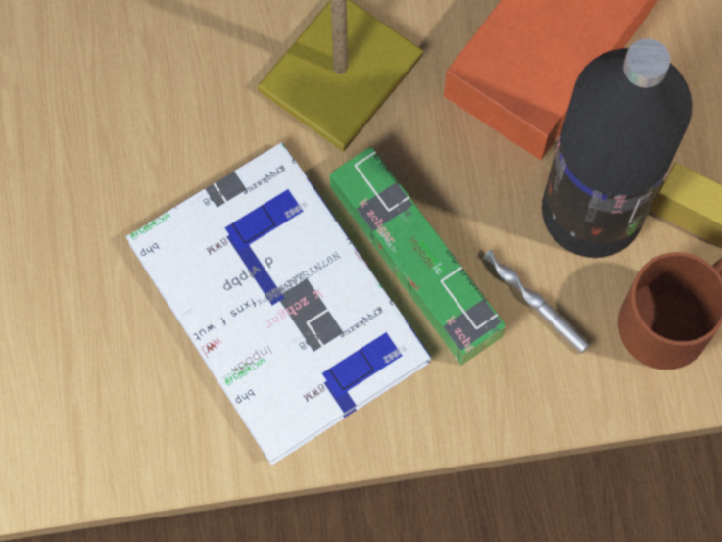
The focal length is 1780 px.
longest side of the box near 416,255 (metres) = 0.2
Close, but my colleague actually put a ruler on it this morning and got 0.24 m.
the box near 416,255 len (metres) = 0.24
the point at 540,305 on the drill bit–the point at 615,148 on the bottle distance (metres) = 0.29
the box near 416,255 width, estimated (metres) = 0.06
